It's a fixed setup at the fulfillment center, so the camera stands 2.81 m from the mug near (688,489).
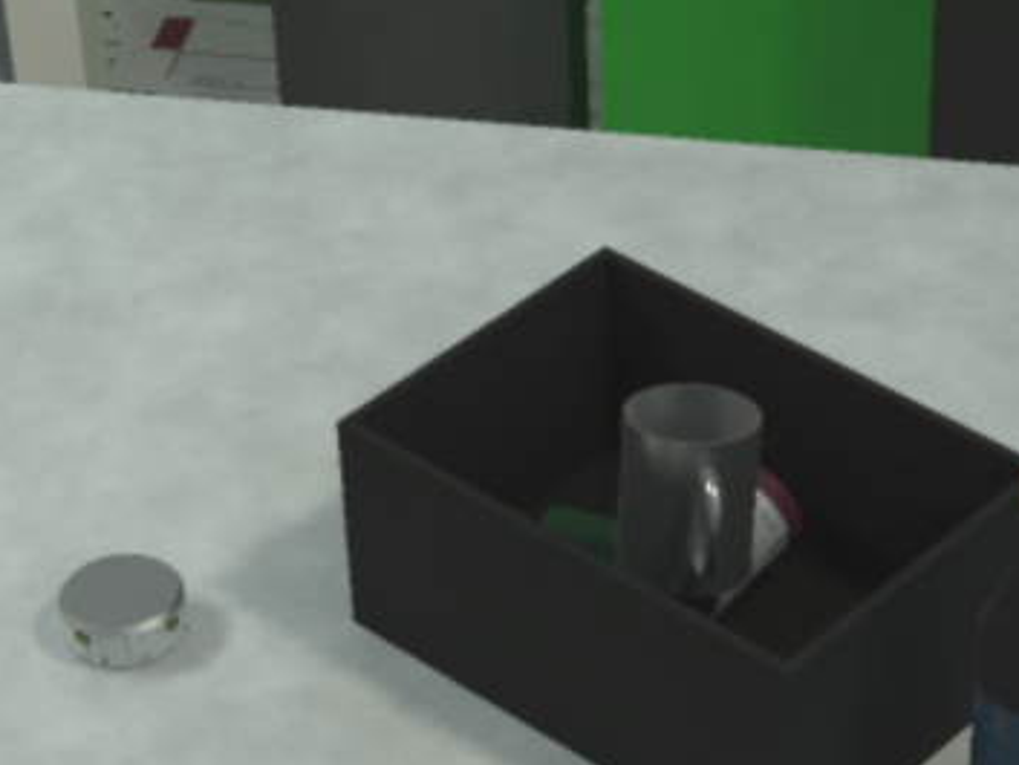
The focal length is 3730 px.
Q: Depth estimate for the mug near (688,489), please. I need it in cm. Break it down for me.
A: Distance = 281.0 cm (from the question)
There's nothing to calculate: the depth is 281.0 cm.
